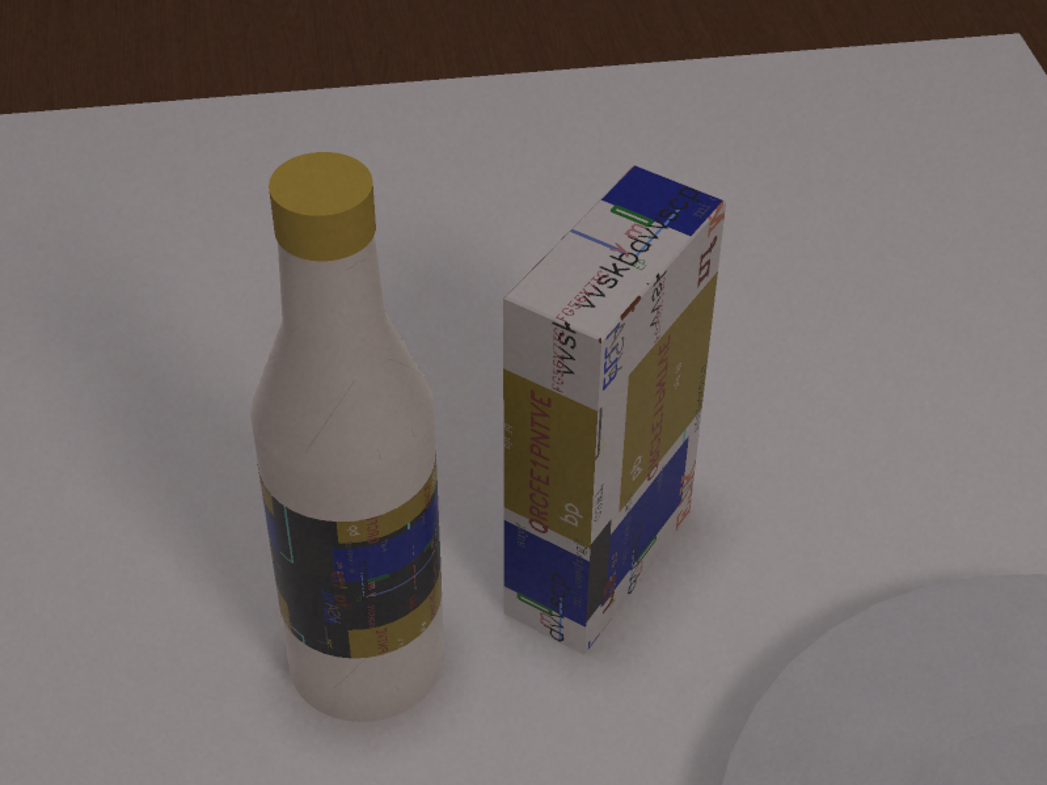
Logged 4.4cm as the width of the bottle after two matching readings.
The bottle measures 4.4cm across.
